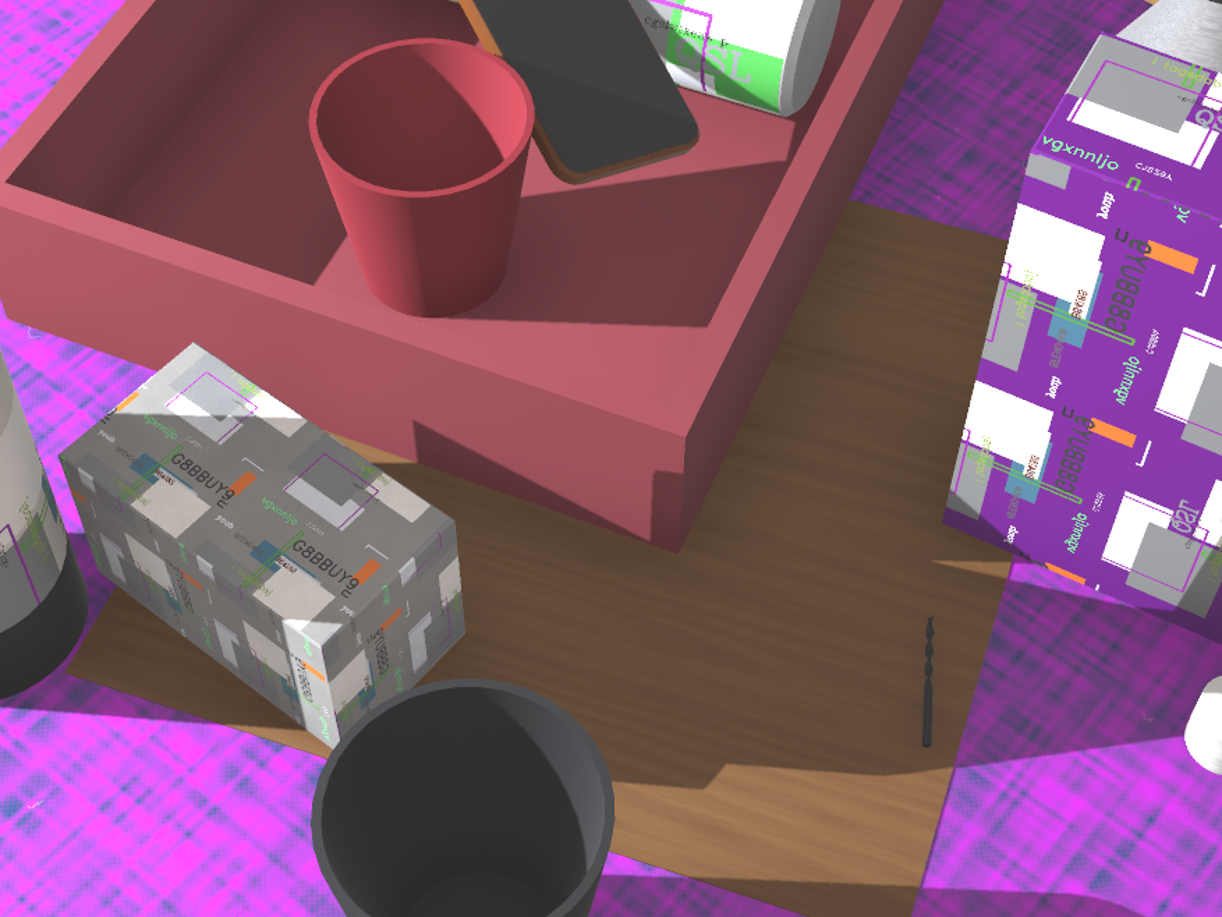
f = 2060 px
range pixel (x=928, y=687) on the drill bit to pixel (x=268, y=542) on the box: 9.6 inches
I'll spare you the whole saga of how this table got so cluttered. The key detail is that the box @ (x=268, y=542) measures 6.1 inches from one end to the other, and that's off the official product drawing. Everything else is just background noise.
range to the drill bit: 31.1 inches
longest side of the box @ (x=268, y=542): 6.1 inches
